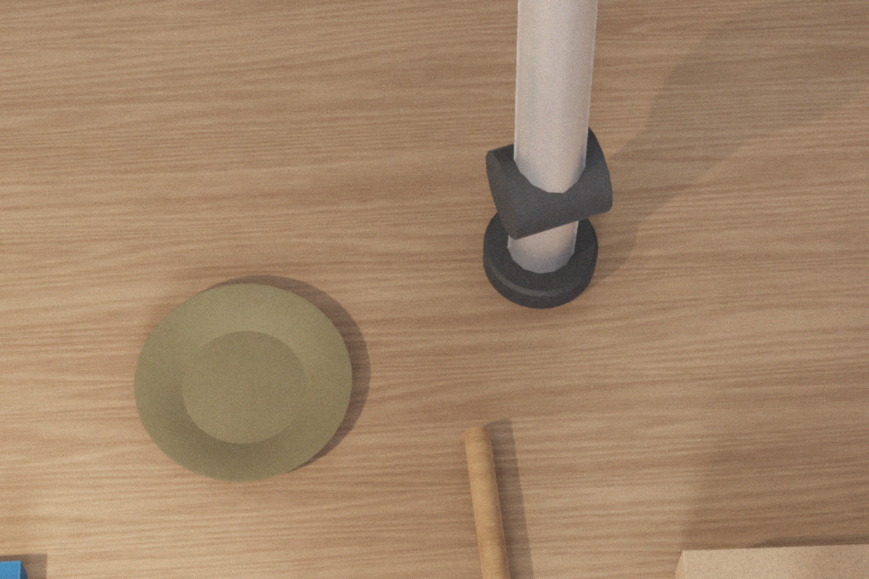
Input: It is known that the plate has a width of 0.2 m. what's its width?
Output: 0.2 m.
